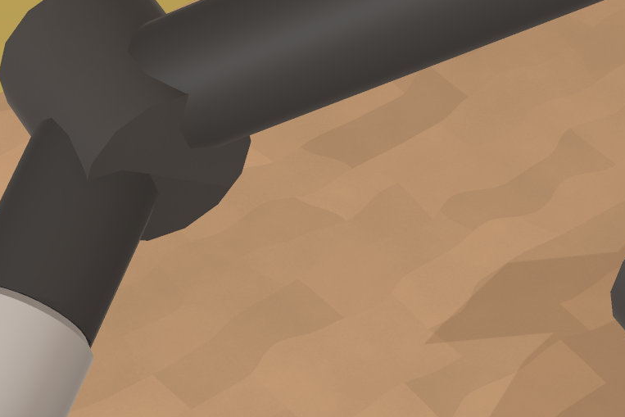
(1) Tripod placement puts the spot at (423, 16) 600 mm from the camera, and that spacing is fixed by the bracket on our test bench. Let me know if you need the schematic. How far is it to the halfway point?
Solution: 300 mm.
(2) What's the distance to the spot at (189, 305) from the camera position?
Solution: 821 mm.
